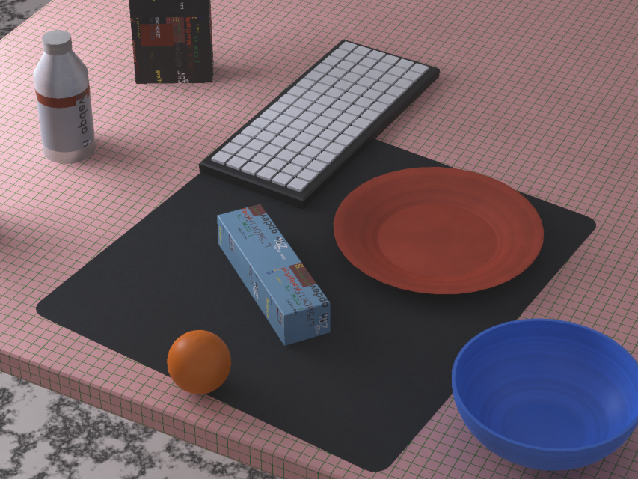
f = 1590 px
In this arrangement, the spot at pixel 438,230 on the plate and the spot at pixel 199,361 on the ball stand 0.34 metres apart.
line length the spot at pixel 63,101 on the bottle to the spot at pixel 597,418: 0.66 metres
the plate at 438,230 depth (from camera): 1.62 metres
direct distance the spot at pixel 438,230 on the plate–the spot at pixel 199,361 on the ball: 0.34 metres
